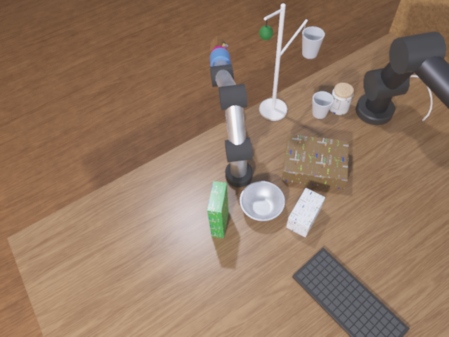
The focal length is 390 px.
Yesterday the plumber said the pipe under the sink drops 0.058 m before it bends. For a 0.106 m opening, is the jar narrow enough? yes
